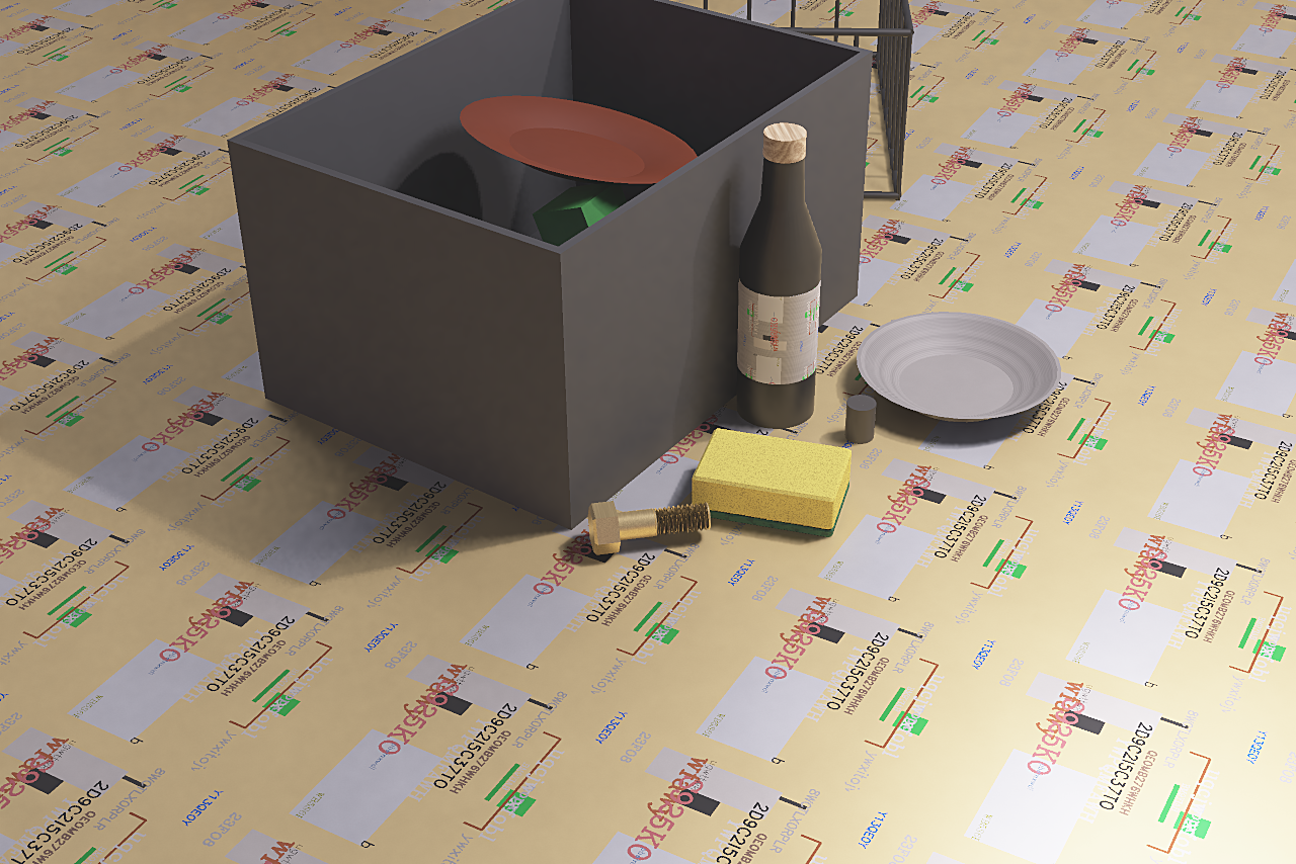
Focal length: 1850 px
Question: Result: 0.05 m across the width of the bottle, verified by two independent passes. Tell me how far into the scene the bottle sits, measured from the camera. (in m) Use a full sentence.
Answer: The bottle has a depth from the camera of 1.14 m.

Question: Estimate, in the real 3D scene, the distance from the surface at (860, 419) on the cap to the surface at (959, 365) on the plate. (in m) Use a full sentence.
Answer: The distance from the surface at (860, 419) on the cap to the surface at (959, 365) on the plate is 0.12 m.

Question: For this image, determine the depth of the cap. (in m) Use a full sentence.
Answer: The distance between the lens and the cap is 1.17 m.

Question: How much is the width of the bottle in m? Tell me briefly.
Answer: Measured across, the bottle comes to 0.05 m.

